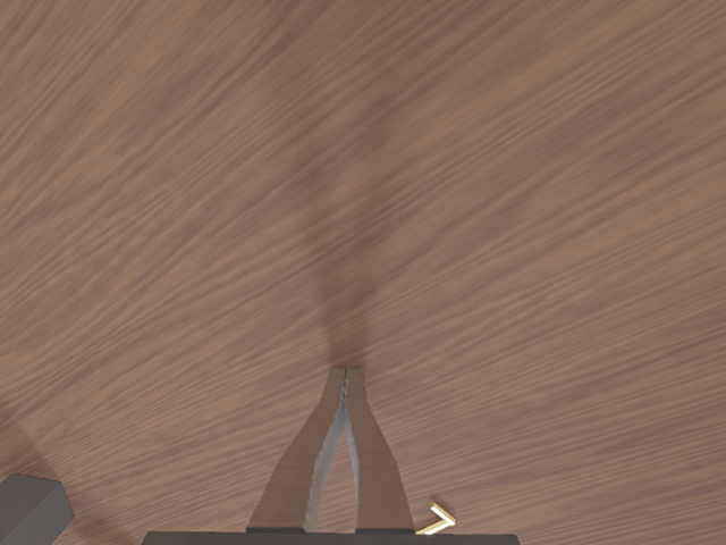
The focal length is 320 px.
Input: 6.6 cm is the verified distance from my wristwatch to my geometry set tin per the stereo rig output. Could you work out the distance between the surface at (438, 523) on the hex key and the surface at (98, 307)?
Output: Roughly 19 cm.
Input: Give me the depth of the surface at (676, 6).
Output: Roughly 8 cm.
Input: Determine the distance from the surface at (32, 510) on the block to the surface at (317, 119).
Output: Roughly 24.8 cm.
